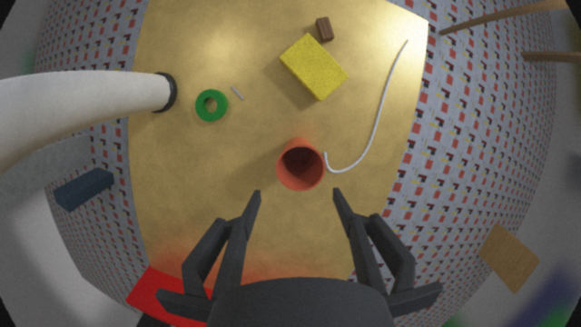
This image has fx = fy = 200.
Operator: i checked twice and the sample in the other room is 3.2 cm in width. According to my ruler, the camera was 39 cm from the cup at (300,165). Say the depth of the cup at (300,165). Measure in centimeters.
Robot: 39 cm
